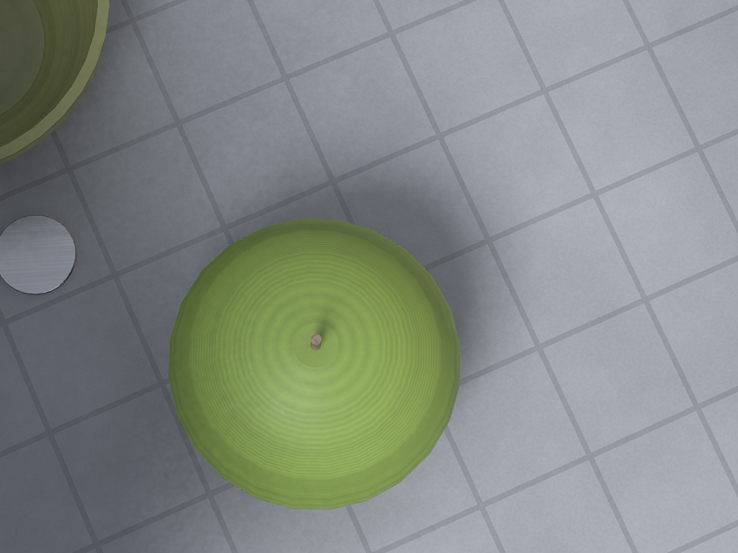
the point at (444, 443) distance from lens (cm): 47.2
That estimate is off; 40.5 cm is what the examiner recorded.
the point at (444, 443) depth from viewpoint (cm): 40.5
